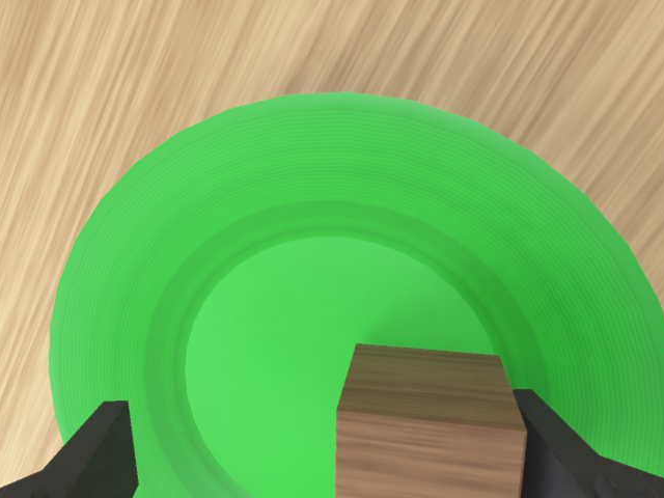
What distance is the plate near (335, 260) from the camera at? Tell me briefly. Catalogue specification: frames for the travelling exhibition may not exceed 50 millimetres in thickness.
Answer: 123 millimetres from the camera.
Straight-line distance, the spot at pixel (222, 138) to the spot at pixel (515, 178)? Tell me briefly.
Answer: Estimated: 60 millimetres.
